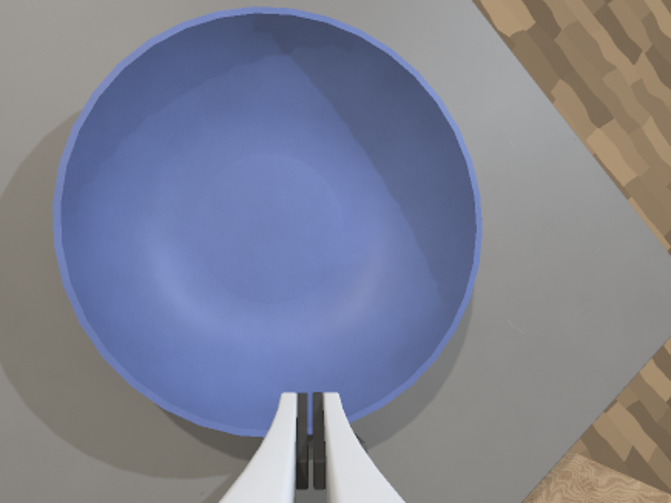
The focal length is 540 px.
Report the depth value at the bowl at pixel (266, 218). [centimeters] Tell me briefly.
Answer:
It's 27.6 cm away.
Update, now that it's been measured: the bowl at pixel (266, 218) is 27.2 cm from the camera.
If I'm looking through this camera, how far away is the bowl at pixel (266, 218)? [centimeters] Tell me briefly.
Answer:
That's 27.2 cm.
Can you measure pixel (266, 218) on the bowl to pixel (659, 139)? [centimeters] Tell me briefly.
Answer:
Straight line: 116.8 cm.
